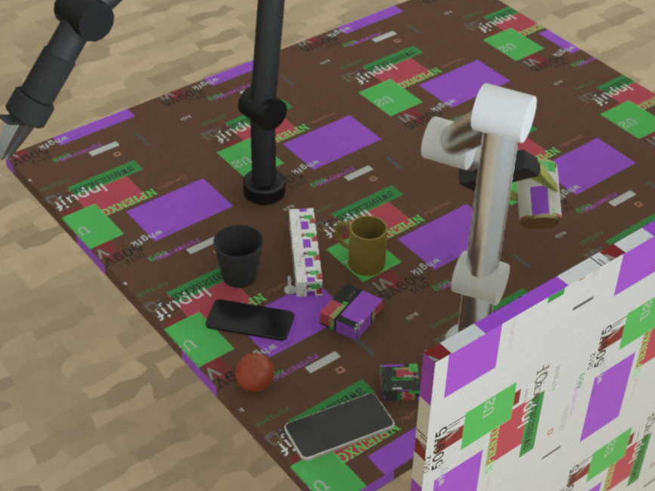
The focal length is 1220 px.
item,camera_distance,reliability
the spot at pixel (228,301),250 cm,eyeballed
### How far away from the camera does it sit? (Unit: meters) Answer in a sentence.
Along the camera's viewing axis, the spot at pixel (228,301) is 2.11 meters out.

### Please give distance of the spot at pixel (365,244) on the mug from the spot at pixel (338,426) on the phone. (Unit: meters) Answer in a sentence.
The 3D distance between the spot at pixel (365,244) on the mug and the spot at pixel (338,426) on the phone comes to 0.37 meters.

